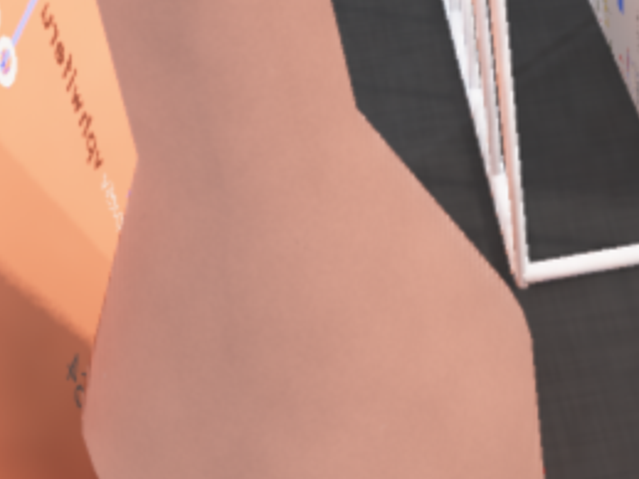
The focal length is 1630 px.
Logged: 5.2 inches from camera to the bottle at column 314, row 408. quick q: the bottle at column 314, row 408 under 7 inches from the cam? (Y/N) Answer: Y.
